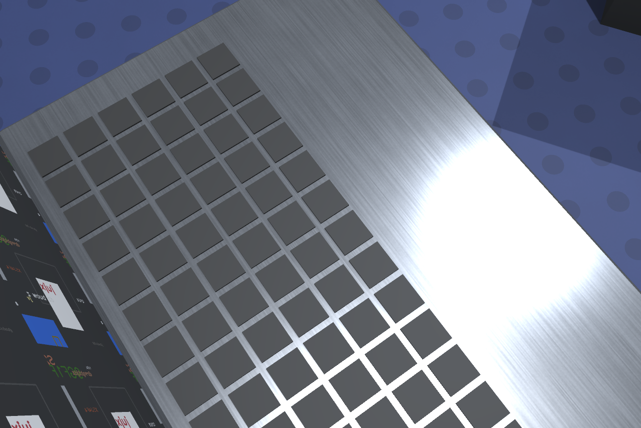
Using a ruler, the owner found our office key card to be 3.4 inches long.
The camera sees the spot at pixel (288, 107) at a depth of 13.3 inches.
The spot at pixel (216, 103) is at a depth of 13.3 inches.
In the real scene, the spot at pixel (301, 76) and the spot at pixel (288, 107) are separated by 0.7 inches, point to point.
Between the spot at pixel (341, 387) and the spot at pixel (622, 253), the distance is 5.8 inches.
